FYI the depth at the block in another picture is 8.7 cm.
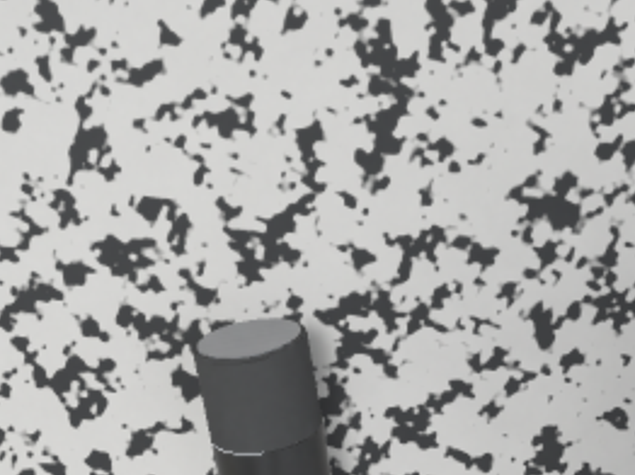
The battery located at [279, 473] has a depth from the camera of 13.9 cm.
